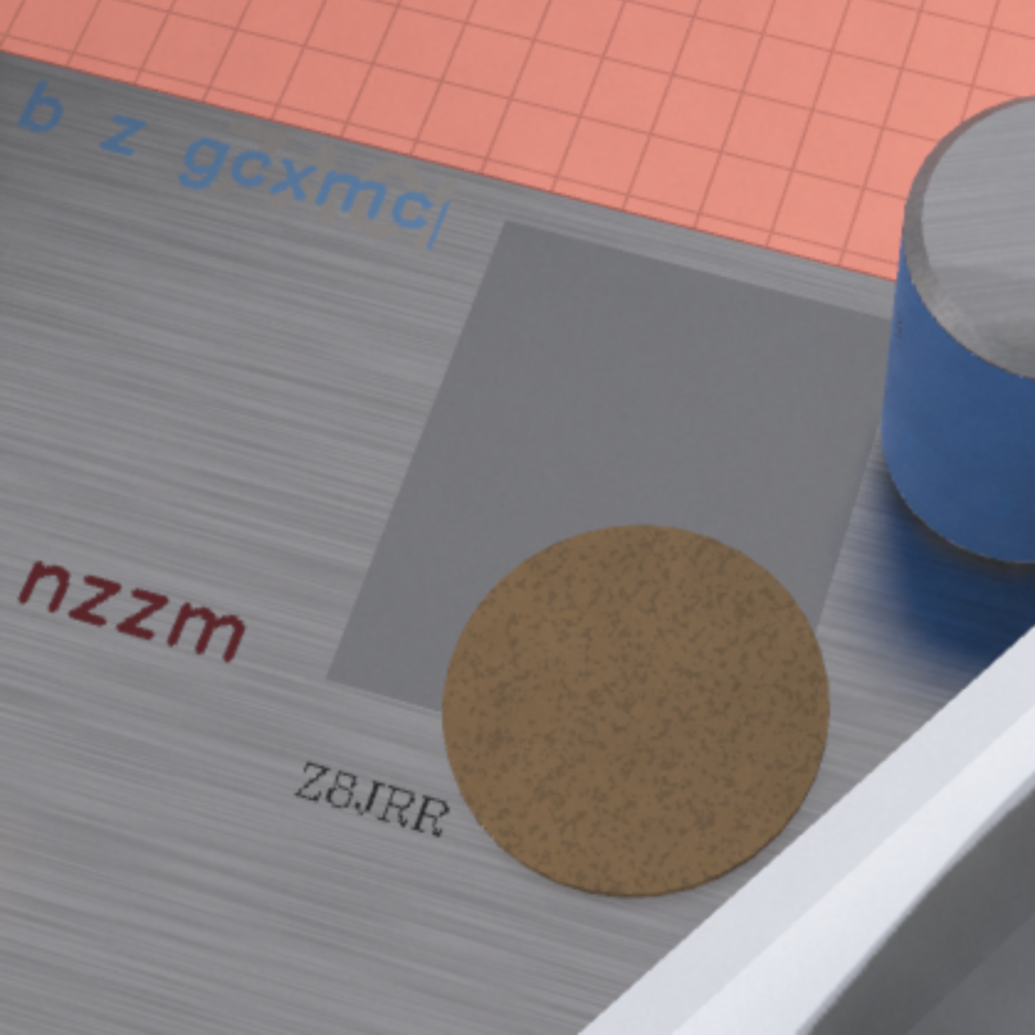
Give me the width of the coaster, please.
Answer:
0.095 meters
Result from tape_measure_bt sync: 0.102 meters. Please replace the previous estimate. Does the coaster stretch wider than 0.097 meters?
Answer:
yes
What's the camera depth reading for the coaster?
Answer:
0.625 meters
